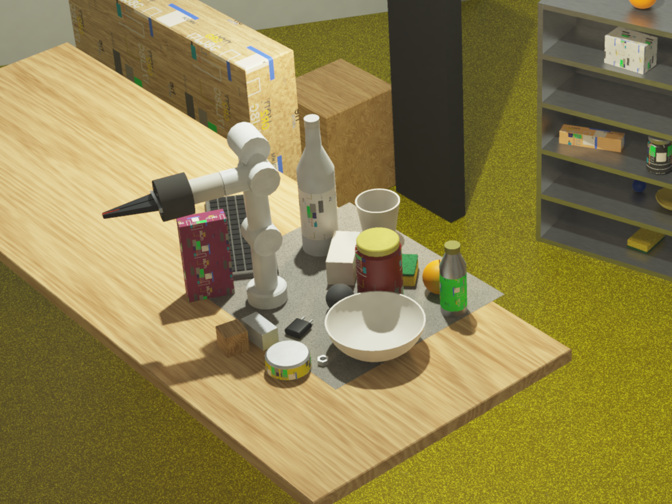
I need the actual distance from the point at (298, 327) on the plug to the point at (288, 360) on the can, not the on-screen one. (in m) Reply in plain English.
The Euclidean distance from the point at (298, 327) on the plug to the point at (288, 360) on the can measures 0.13 m.
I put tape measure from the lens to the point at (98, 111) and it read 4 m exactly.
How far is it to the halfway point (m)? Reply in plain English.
That comes to 2 m.
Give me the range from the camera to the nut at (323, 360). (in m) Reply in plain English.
Seen from the camera, the nut at (323, 360) lies at a depth of 3.14 m.
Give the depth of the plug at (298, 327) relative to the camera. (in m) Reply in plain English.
In camera coordinates, the plug at (298, 327) has a depth of 3.22 m.
